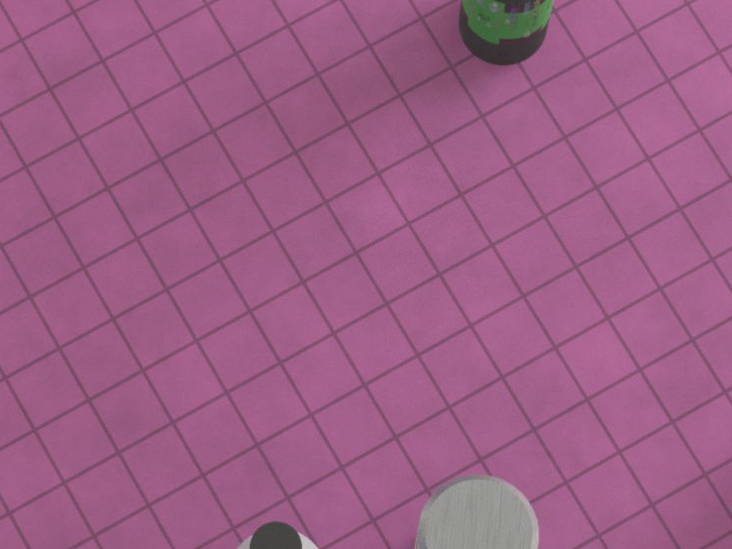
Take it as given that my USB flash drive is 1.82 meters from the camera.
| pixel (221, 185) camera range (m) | 2.13 |
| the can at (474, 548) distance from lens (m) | 1.96 |
